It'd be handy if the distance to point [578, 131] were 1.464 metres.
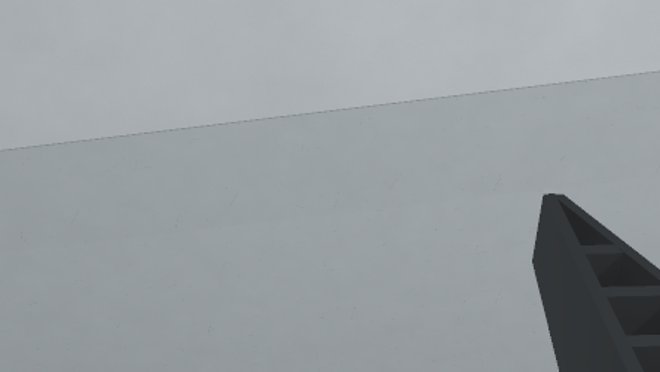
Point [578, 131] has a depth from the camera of 1.488 metres.
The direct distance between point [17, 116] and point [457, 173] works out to 1.174 metres.
